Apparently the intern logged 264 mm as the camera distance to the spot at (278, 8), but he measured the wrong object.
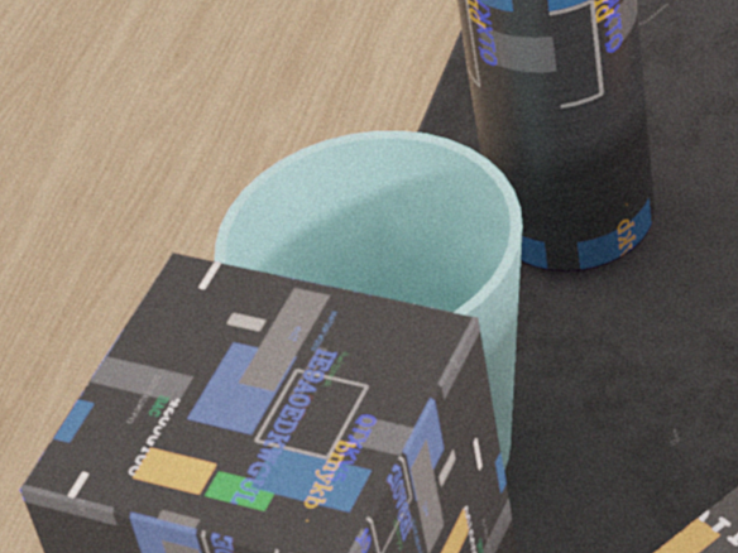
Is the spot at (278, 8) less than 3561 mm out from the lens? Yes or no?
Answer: yes
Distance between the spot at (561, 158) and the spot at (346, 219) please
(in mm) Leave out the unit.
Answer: 72
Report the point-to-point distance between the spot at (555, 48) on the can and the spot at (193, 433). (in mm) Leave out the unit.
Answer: 252
